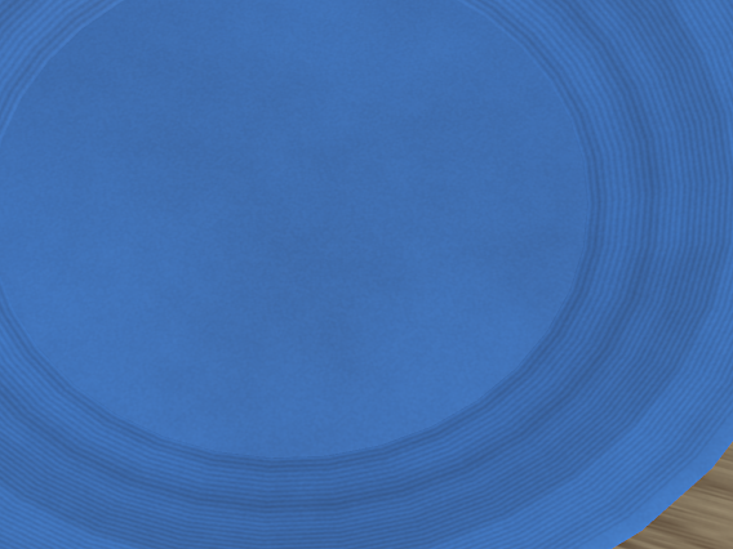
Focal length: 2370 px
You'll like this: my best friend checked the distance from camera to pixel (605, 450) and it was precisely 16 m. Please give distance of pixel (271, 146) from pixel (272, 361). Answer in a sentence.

It's about 1.9 inches.

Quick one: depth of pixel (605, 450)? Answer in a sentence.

About 16 inches, going by the photo. Is 16 m a typo?

